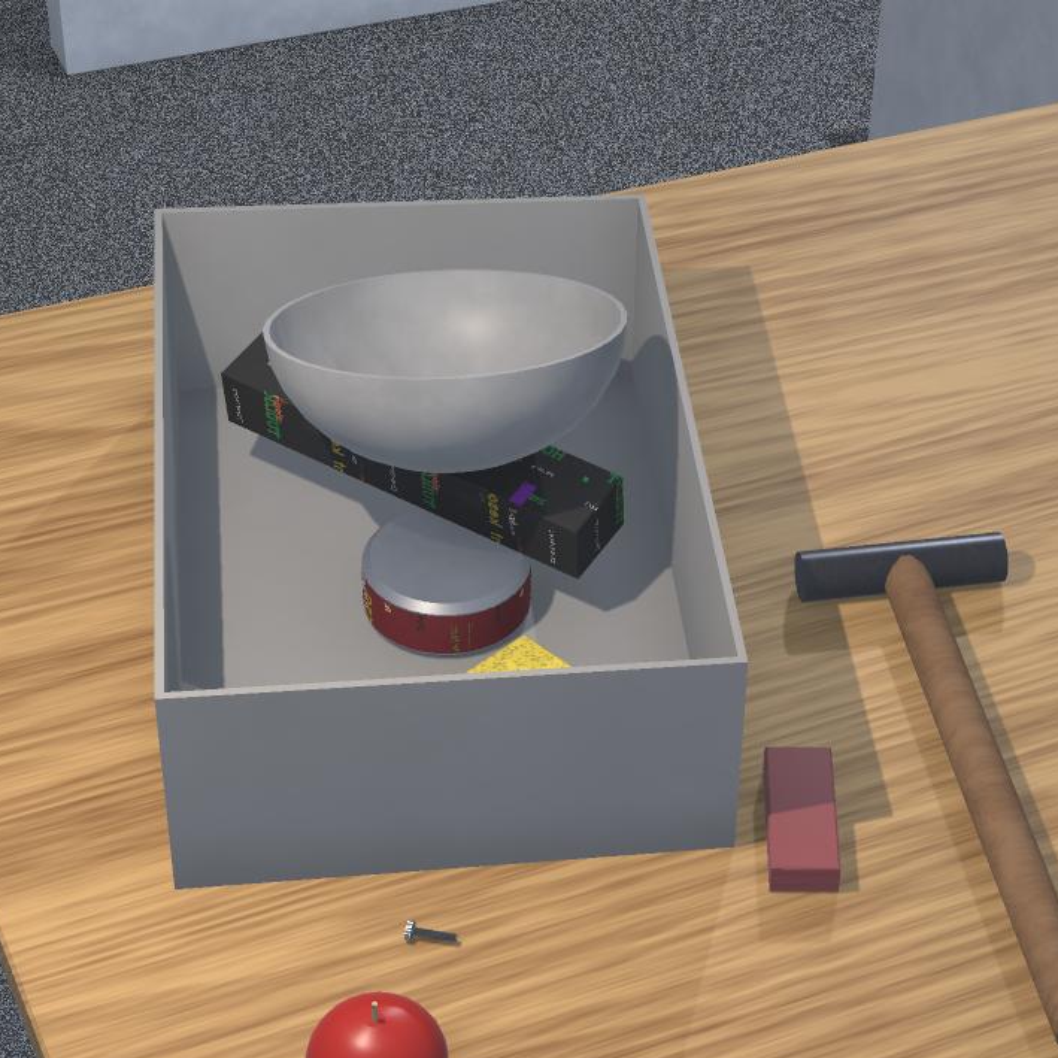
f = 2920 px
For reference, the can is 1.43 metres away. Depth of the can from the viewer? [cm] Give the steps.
Depth = 143.0 cm (your figure)
No estimate is needed, so the answer is 143.0 cm.
